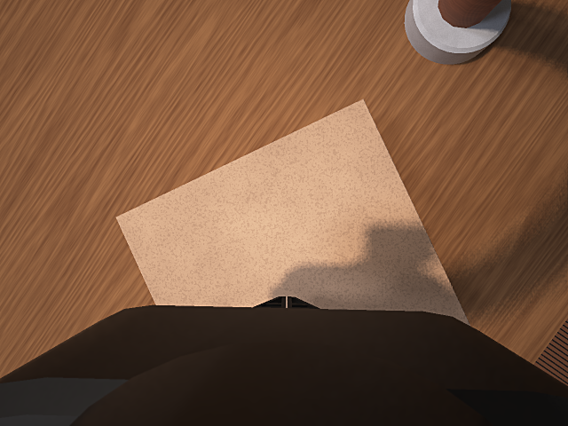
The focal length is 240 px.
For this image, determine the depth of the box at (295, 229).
~17.9 centimeters.
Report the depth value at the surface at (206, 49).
~25.2 centimeters.
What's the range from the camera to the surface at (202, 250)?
~18.2 centimeters.
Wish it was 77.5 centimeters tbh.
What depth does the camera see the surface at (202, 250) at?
~18.2 centimeters.
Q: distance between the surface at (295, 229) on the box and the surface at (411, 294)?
~9.7 centimeters.
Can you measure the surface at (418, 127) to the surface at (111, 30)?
~33.7 centimeters.
